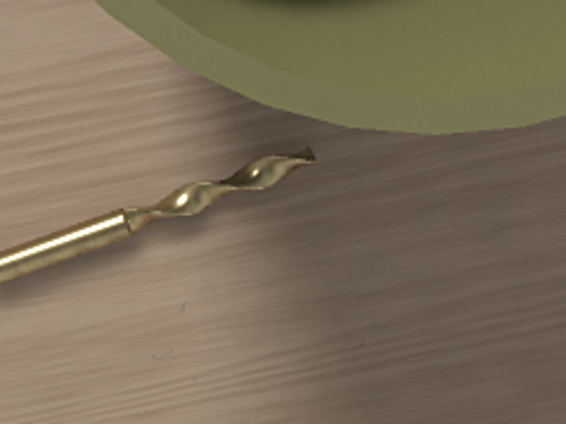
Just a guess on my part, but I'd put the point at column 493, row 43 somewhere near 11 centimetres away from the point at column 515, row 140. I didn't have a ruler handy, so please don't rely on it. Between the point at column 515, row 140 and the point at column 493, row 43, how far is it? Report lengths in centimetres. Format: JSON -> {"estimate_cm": 9.2}
